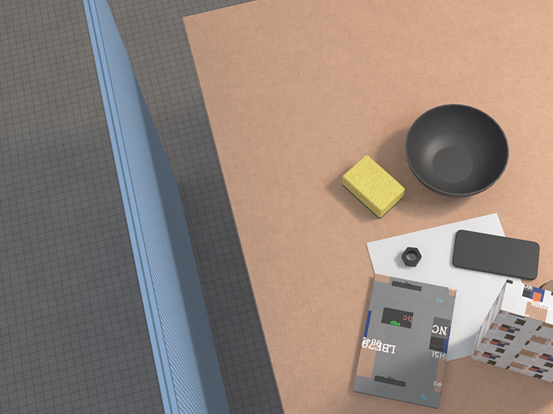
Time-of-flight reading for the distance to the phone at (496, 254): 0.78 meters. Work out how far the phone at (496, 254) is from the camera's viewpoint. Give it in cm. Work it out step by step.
Depth ≈ 78.0 cm (your figure)
There's nothing to calculate: the depth is 78.0 cm.
